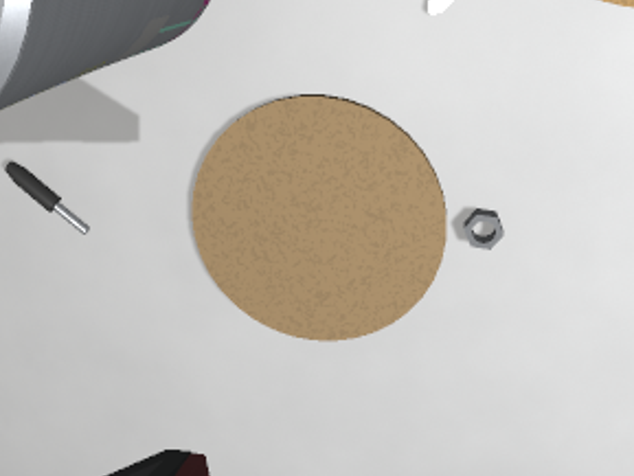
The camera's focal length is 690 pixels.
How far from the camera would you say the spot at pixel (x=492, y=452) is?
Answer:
291 millimetres
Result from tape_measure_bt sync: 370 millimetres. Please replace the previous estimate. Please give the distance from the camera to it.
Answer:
370 millimetres
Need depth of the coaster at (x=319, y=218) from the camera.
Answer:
328 millimetres
